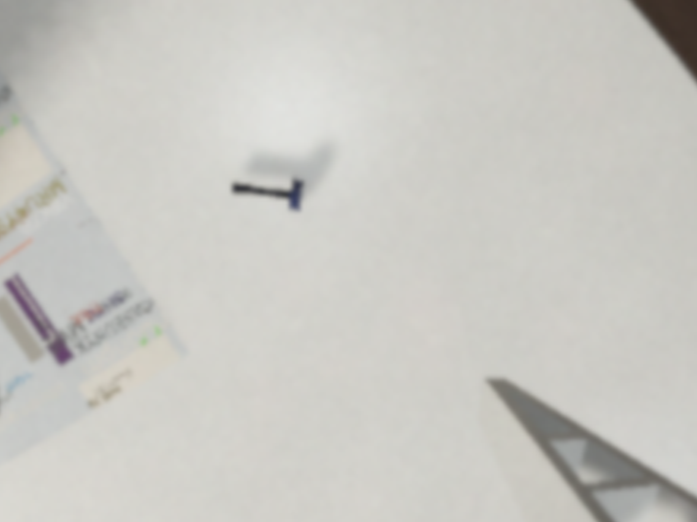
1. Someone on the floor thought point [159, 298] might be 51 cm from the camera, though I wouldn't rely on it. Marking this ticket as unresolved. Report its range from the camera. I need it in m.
0.377
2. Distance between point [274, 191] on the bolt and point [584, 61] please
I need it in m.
0.159
